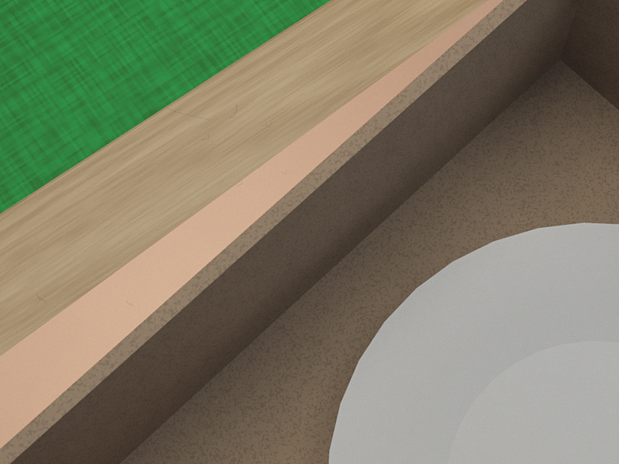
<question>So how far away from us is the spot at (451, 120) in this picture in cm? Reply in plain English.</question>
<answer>The range from the camera to the spot at (451, 120) is 60.9 cm.</answer>
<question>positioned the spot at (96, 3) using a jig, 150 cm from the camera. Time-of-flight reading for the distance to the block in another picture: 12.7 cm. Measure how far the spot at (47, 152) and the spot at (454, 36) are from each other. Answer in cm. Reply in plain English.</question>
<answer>The direct distance between the spot at (47, 152) and the spot at (454, 36) works out to 80.9 cm.</answer>
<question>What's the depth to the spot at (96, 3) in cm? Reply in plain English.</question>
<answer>The spot at (96, 3) is at a depth of 150 cm.</answer>
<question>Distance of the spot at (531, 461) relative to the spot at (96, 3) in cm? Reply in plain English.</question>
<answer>From the spot at (96, 3) to the spot at (531, 461) it is 100.5 cm.</answer>
